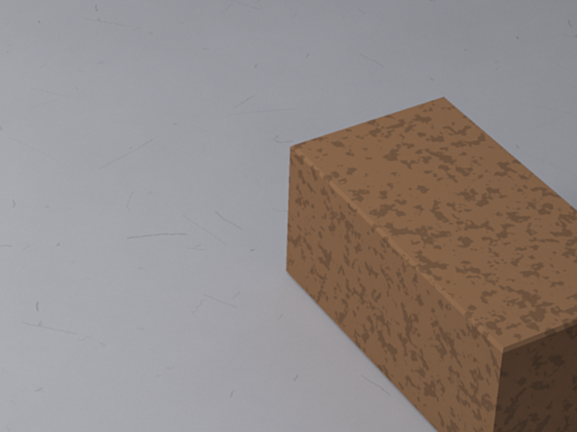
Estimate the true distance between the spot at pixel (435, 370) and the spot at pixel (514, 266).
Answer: 32 mm
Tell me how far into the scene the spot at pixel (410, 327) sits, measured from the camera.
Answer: 502 mm
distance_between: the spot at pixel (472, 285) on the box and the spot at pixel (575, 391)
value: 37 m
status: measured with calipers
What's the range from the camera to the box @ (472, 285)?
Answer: 485 mm
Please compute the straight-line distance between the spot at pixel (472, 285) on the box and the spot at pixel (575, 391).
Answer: That 37 m doesn't fit this picture. I'd estimate 37 mm.
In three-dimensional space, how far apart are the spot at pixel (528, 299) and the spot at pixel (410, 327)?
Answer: 35 mm
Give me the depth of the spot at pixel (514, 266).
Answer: 491 mm
